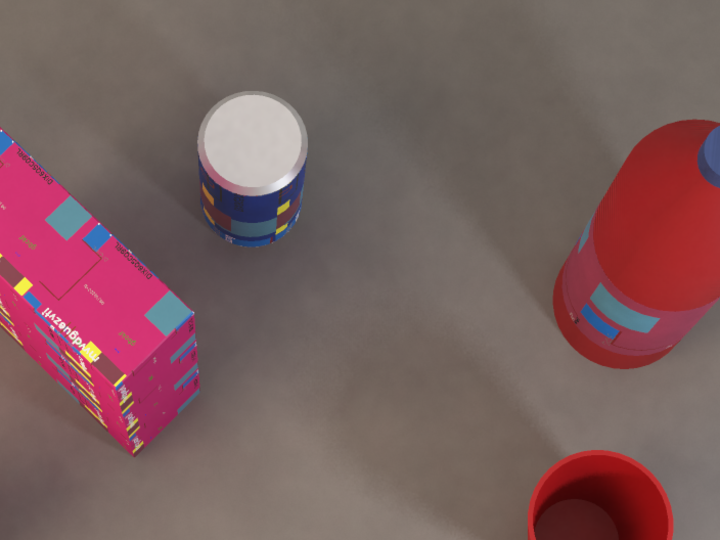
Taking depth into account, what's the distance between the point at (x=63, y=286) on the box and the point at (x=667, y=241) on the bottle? 0.321 metres
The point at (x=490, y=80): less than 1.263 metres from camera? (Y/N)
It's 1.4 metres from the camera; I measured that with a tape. N.
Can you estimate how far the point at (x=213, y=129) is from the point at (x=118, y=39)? Straight line: 0.176 metres.
